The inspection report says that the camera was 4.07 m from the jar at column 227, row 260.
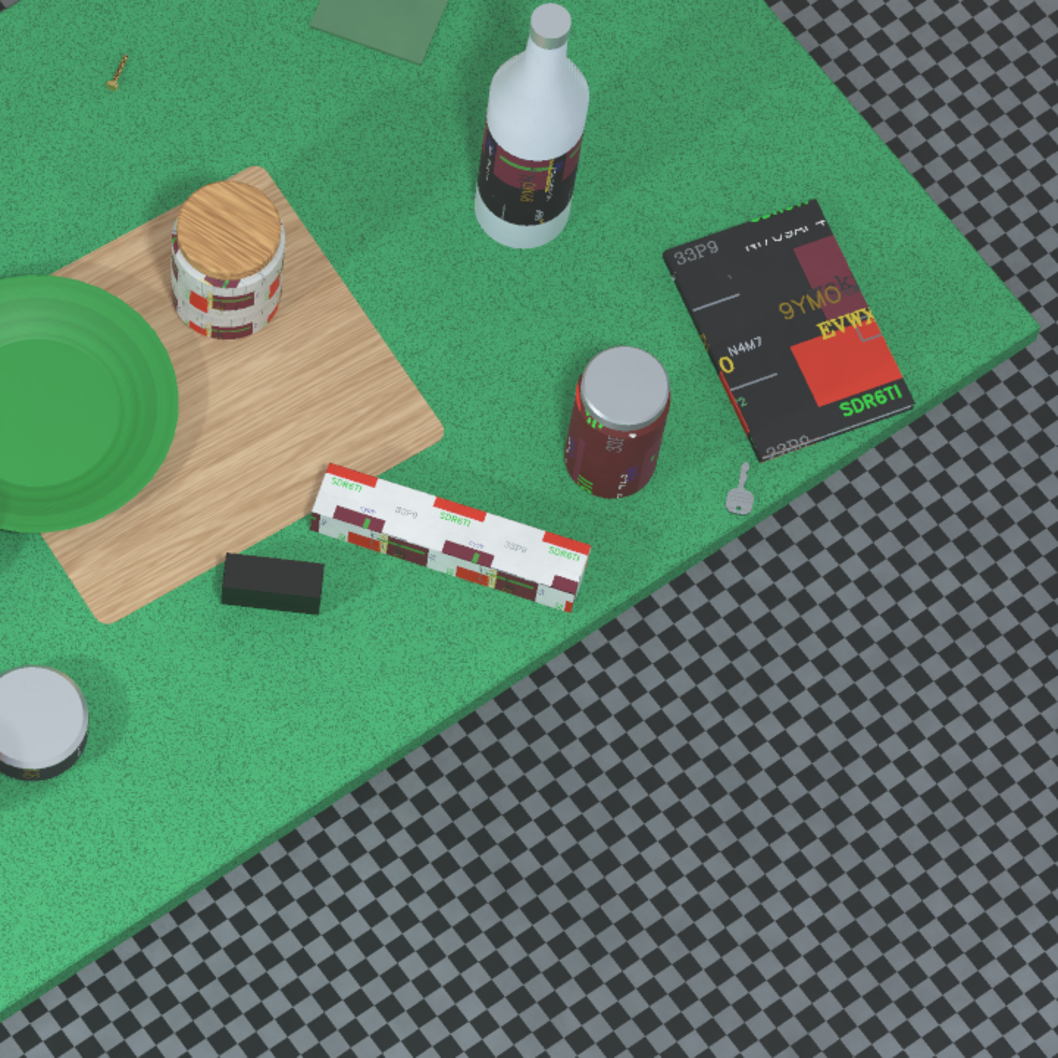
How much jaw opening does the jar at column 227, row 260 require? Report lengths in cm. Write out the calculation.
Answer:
Distance = 407.0 cm (as stated)
Endpoints: (173, 258), (283, 261)
Span in pixels = sqrt((283 - 173)^2 + (261 - 258)^2) = 110 px
Focal length ≈ 5130 px
Real span = distance * span in pixels / focal length = 407.0 * 110 / 5130 = 8.7 cm
